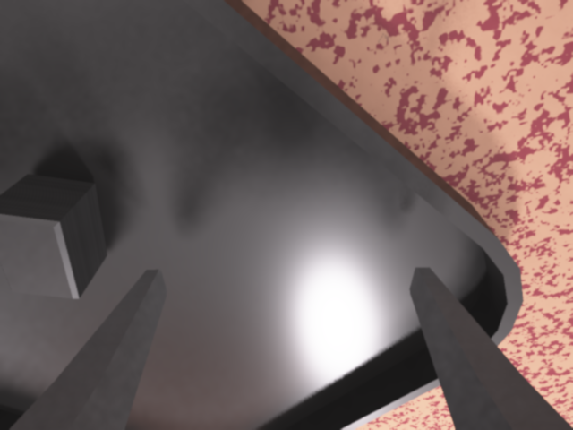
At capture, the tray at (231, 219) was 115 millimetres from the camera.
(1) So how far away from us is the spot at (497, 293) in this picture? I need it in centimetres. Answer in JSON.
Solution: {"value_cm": 12.1}
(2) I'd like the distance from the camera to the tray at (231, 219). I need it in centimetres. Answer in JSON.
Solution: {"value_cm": 11.5}
